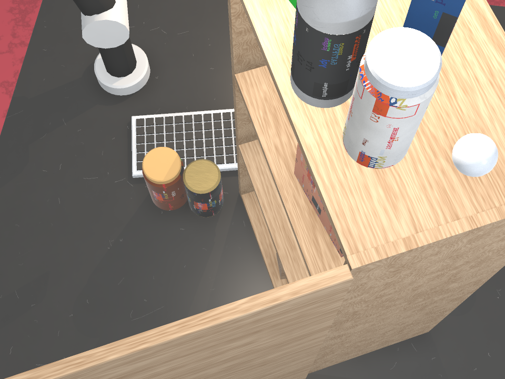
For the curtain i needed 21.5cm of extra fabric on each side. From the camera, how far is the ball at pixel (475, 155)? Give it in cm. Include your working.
Real size ≈ 3.8 cm
Opposite edges: (452, 155), (497, 155)
Apparent size = 497 − 452 = 45 px
Focal length ≈ 680 px
Distance = focal length × real size ÷ apparent size = 680 × 3.8 ÷ 45 = 57.4 cm
